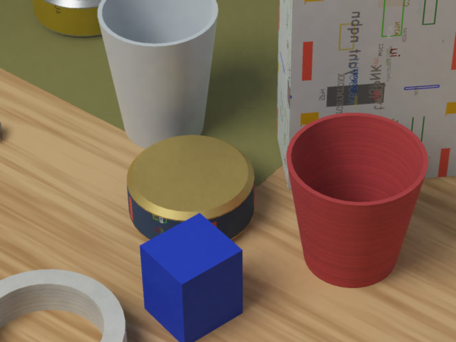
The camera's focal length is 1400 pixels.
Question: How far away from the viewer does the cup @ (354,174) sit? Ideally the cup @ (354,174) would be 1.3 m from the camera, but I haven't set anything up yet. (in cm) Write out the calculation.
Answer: True size ≈ 8.0 cm
Opposite edges: (289, 178), (410, 218)
Apparent size = √((410 − 289)² + (218 − 178)²) = 127 px
Distance = focal length × true size / apparent size = 1400 × 8.0 / 127 = 88.2 cm
